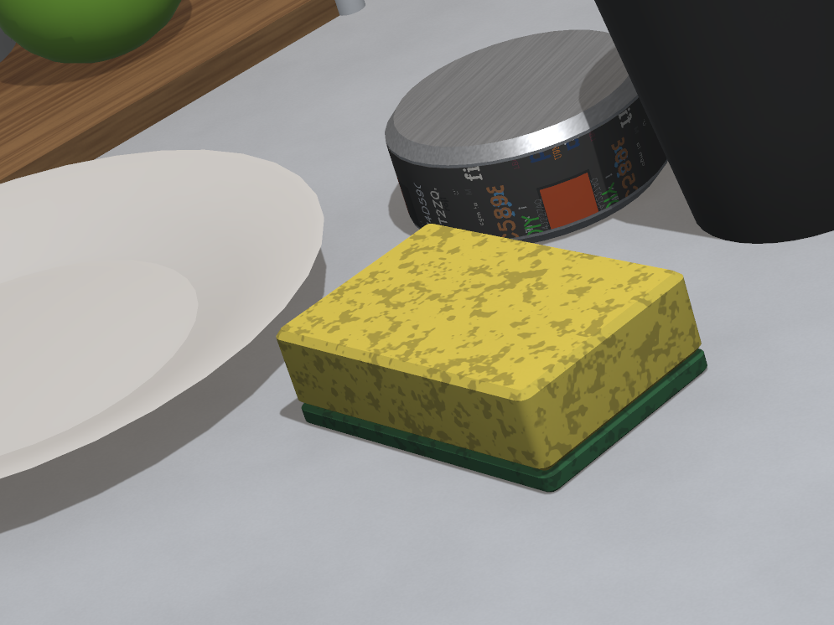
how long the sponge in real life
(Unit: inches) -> 4.3 in.
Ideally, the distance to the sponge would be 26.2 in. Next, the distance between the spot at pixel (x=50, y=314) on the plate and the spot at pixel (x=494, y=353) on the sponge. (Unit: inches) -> 8.4 in.
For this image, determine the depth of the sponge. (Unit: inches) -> 26.9 in.
